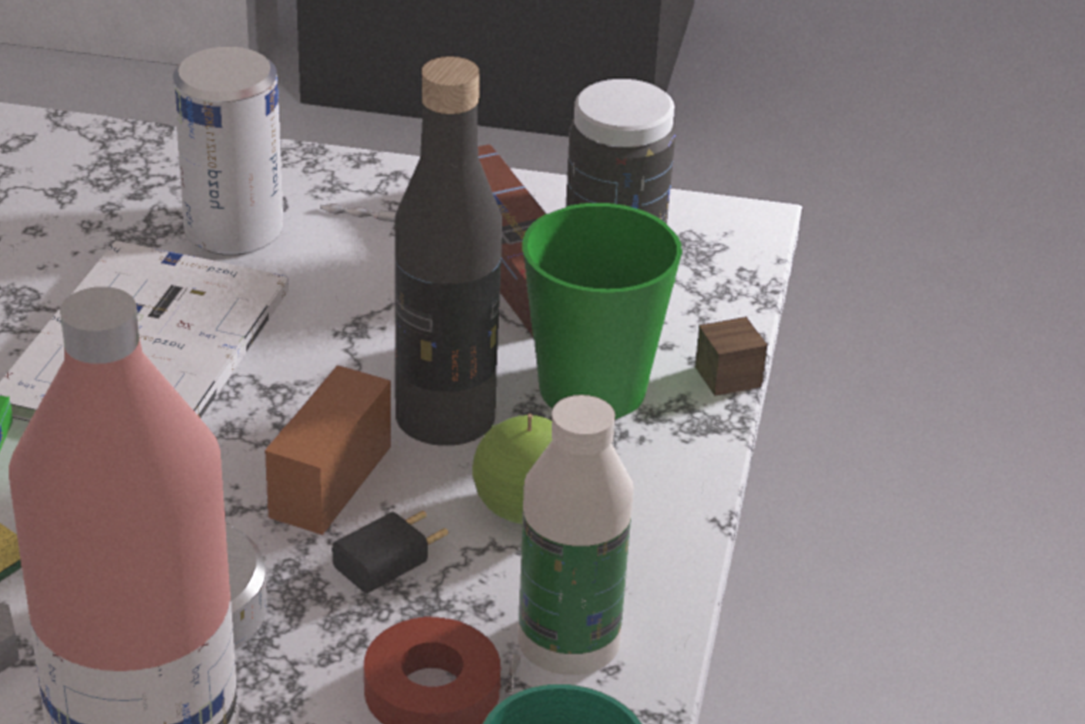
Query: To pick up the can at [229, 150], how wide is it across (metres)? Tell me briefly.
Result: It's about 0.064 m across.
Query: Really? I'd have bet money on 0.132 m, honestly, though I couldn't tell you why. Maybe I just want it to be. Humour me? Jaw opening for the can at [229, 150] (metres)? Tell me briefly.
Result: 0.064 m, roughly.
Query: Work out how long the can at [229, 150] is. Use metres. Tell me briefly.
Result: Somewhere around 0.134 m.
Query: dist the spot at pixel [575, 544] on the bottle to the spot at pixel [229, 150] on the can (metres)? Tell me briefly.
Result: Just about 0.43 m.
